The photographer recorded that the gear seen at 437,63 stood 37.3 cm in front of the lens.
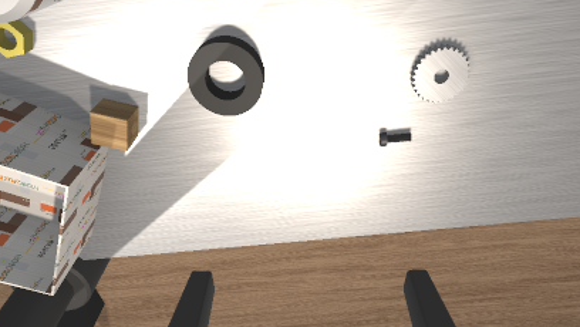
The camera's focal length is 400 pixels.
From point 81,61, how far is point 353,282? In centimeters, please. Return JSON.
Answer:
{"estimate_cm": 164.6}
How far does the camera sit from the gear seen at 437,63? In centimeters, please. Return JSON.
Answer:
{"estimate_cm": 37.3}
